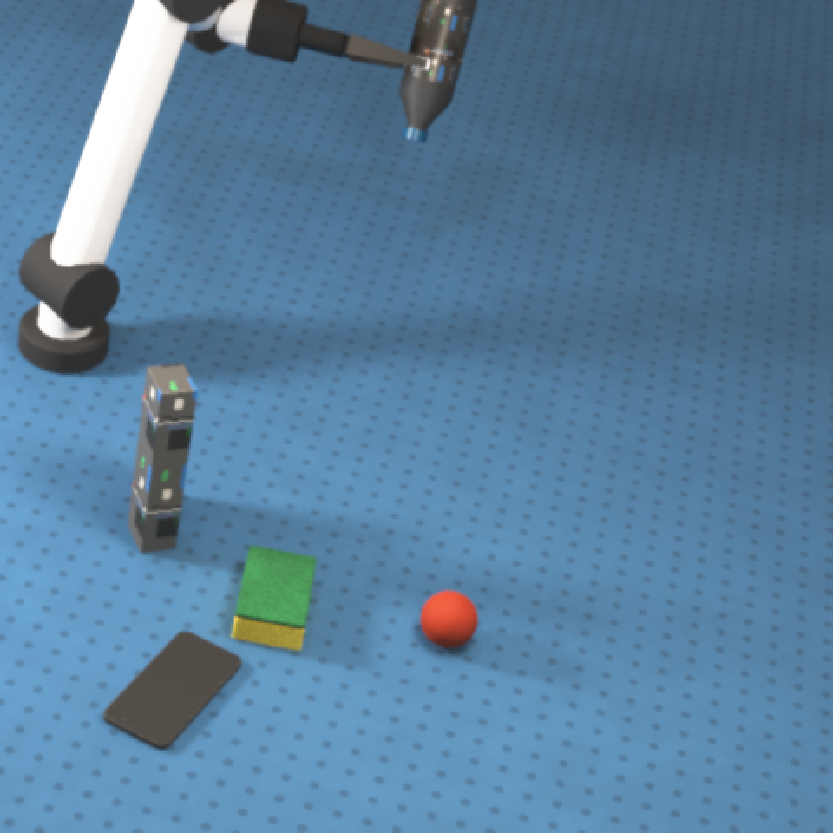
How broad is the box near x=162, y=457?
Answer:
0.05 m
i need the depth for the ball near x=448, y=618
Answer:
2.11 m
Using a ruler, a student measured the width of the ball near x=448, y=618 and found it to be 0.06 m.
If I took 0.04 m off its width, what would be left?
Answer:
0.02 m
